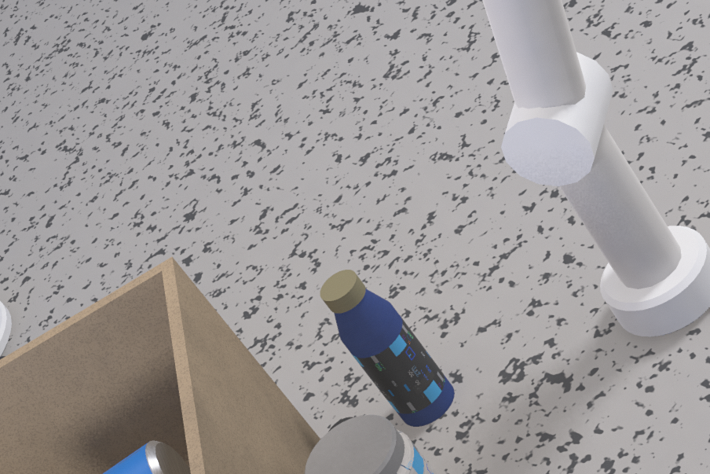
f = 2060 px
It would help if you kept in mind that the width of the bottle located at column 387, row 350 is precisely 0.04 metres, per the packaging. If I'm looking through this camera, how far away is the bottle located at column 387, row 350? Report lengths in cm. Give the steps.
Actual size ~ 4.0 cm (your figure)
Opposite edges: (360, 365), (409, 328)
Size in the image = sqrt((409 - 360)**2 + (365 - 328)**2) = 61 px
Distance from the camera = focal length * actual size / size in the image = 2060 * 4.0 / 61 = 135.1 cm
